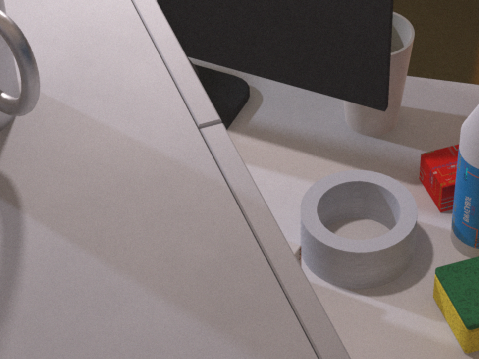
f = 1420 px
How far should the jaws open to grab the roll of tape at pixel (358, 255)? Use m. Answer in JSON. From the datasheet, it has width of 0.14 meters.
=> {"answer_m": 0.14}
